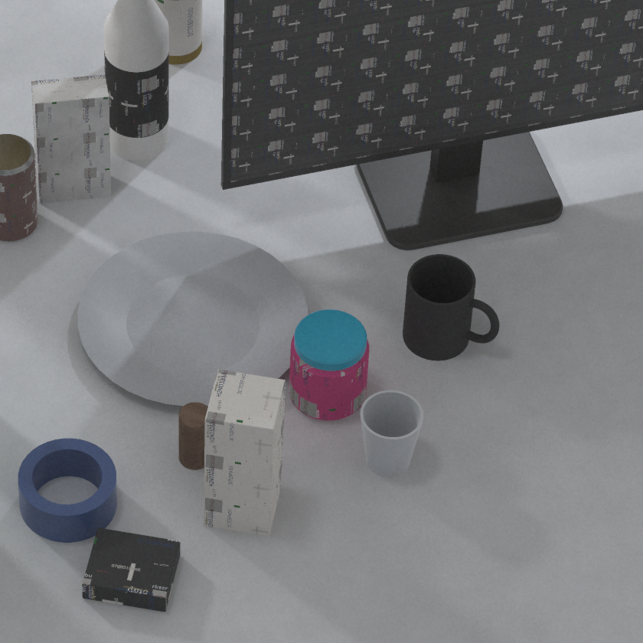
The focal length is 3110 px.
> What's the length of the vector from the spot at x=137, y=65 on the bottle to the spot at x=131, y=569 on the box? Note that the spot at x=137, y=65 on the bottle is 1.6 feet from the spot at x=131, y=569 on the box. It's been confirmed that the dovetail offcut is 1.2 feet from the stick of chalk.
1.6 feet
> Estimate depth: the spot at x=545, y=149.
9.4 feet
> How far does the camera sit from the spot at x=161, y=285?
9 feet
